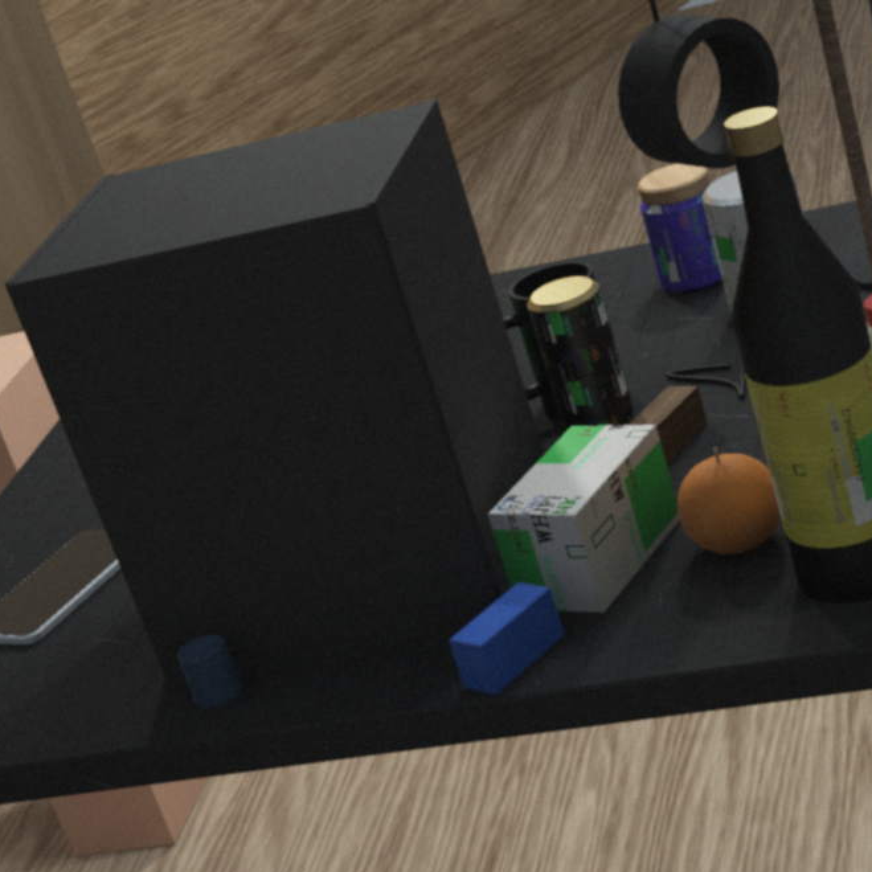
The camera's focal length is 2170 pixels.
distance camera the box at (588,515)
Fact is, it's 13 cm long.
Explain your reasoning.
Actual span = 13.0 cm, as given
Edges: (526, 582), (659, 442)
Apparent span = √((659 - 526)² + (582 - 442)²) = 193 px
Depth = focal length × actual span / apparent span = 2170 × 13.0 / 193 = 146.2 cm
